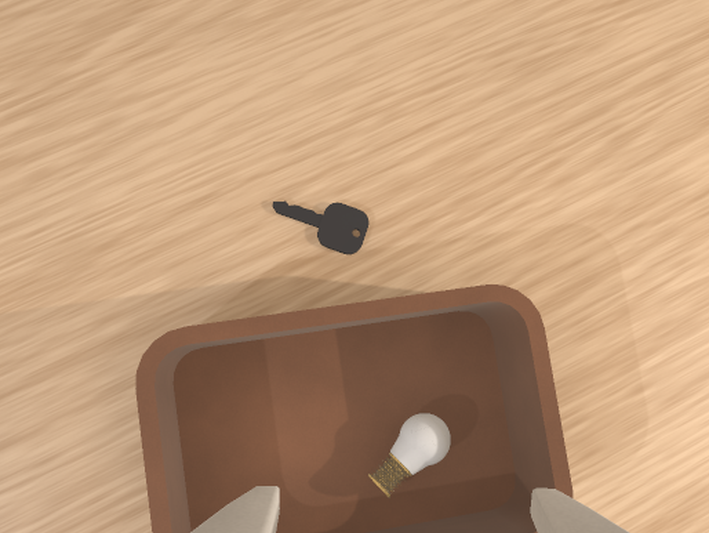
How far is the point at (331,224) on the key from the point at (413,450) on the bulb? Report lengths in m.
About 0.108 m, straight-line.
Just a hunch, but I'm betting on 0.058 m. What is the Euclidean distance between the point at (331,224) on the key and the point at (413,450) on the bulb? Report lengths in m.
0.108 m or so.
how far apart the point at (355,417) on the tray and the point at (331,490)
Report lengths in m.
About 0.034 m, straight-line.
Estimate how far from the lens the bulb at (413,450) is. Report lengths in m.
0.291 m or so.
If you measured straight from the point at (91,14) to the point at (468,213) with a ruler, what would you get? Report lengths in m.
About 0.2 m, straight-line.
